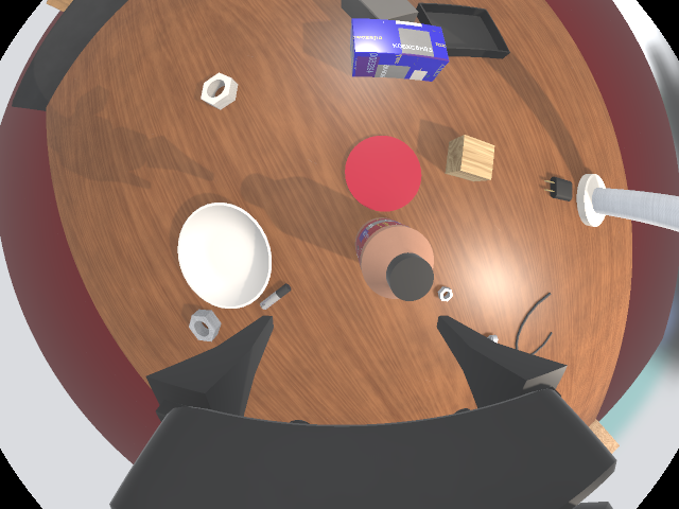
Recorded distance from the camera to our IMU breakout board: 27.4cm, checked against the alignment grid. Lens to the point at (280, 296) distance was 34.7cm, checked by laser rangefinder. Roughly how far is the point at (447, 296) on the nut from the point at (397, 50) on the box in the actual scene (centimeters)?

I get 35.7 centimeters.

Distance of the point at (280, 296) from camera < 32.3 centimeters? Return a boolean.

False

